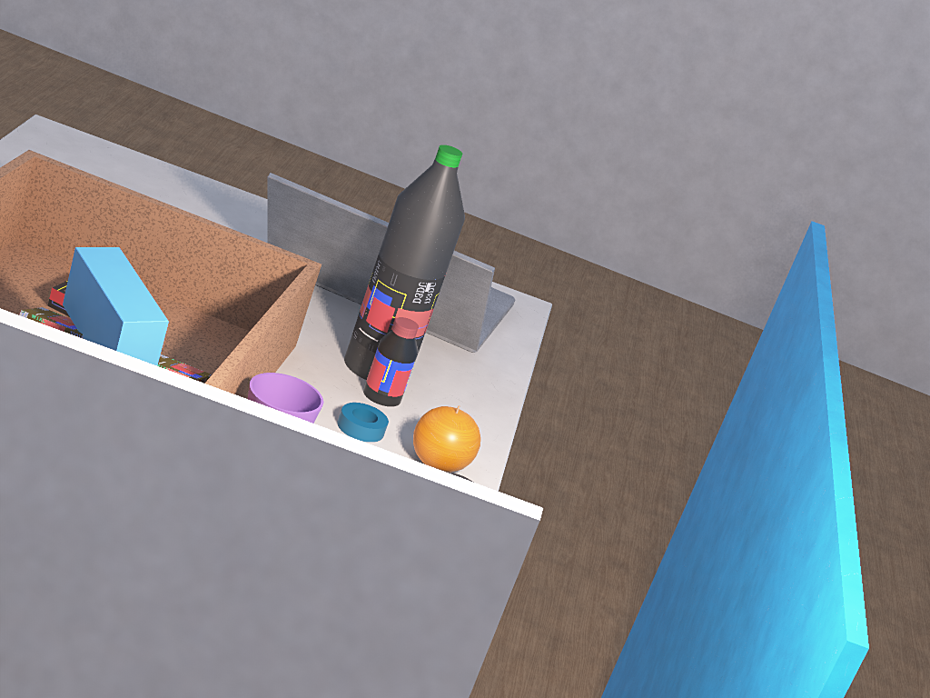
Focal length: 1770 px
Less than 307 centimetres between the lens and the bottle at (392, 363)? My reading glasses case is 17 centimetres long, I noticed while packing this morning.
Yep

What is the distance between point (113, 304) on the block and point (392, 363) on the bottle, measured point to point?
43 centimetres

